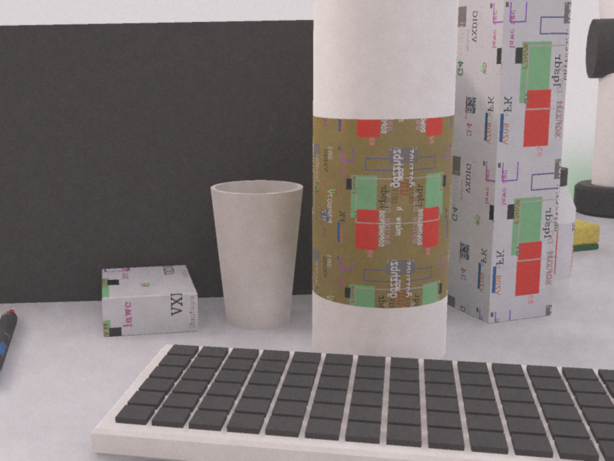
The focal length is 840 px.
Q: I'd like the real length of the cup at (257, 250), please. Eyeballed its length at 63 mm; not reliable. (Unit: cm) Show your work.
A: Distance from the camera ≈ 61.8 cm
Edge pixels: (256, 180), (256, 330)
Size in the image = 330 − 180 = 150 px
Actual size = distance from the camera × size in the image ÷ focal length = 61.8 × 150 ÷ 840 = 11.0 cm
